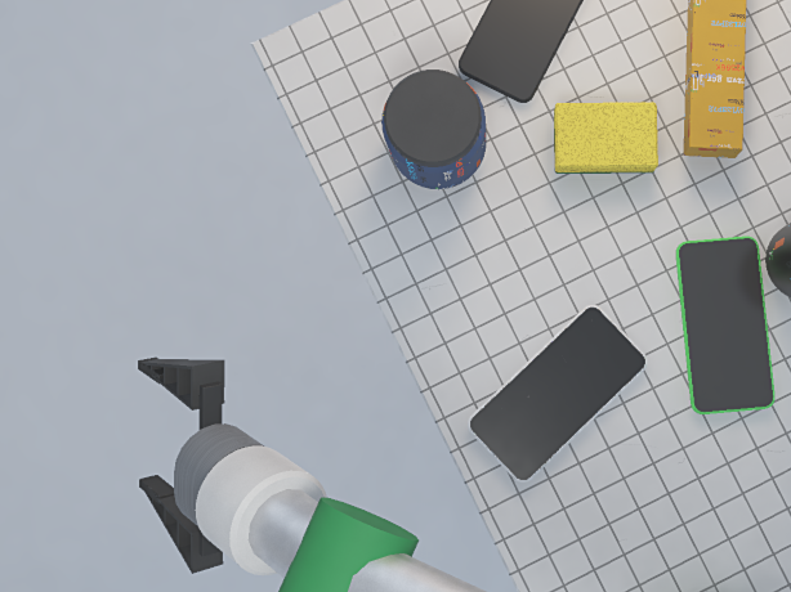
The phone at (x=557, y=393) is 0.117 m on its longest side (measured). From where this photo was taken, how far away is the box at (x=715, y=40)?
The camera is separated from the box at (x=715, y=40) by 0.829 m.
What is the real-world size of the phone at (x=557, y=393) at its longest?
The overall length of the phone at (x=557, y=393) works out to 0.117 m.
